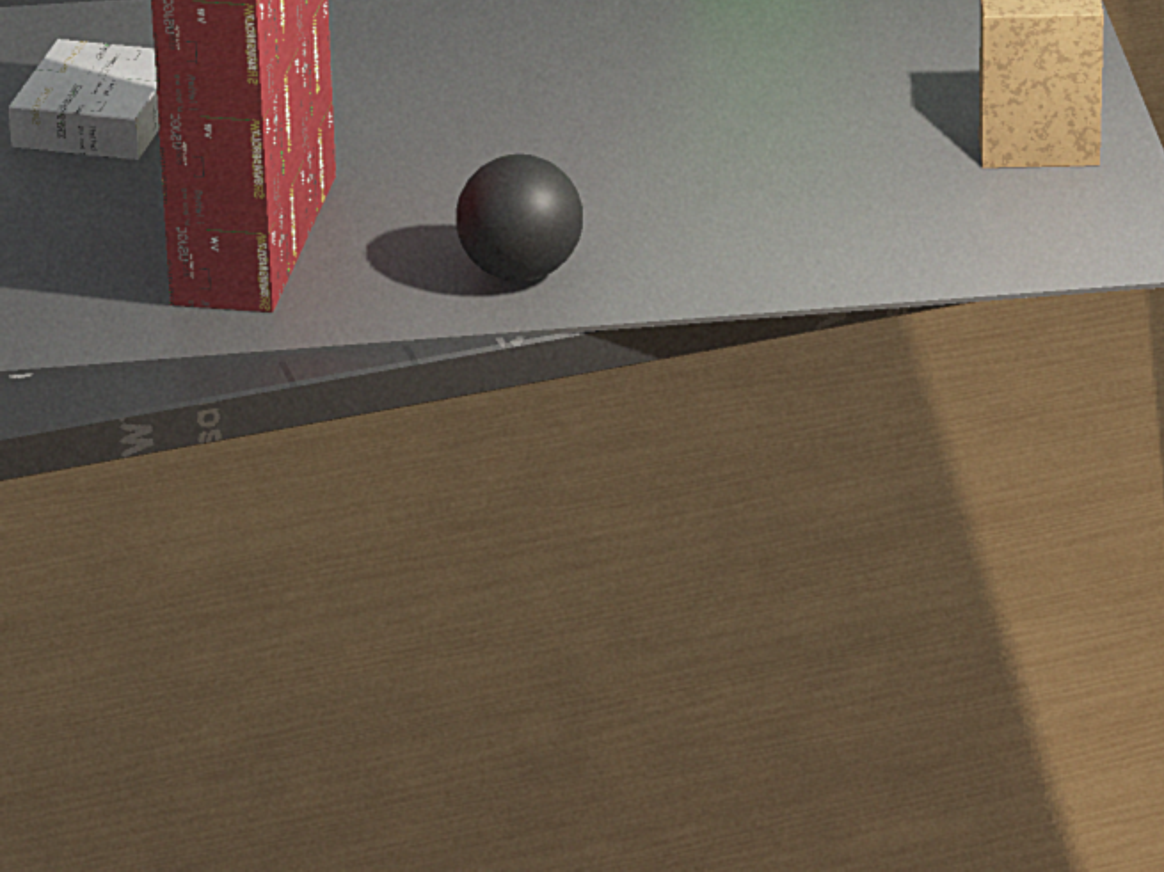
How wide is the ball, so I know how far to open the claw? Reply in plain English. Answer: Probably around 7 centimeters.
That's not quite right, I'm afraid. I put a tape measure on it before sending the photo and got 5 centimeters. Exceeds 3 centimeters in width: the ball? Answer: yep
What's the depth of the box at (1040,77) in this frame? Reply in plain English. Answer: It's 242 centimeters away.
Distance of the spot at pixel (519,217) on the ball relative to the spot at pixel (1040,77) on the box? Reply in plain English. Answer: 24 centimeters
